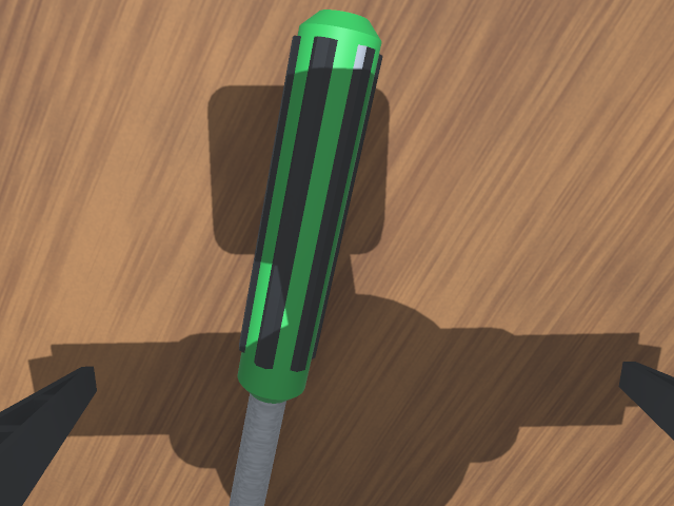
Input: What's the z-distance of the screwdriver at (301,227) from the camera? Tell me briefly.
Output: Estimated at 91 millimeters.
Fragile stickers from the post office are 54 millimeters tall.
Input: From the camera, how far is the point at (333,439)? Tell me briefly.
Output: Its depth is about 124 millimeters.
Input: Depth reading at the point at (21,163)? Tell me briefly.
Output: It's about 98 millimeters away.
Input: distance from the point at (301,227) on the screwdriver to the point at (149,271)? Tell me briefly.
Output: 40 millimeters or so.
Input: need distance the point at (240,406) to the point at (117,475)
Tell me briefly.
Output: It's about 38 millimeters.
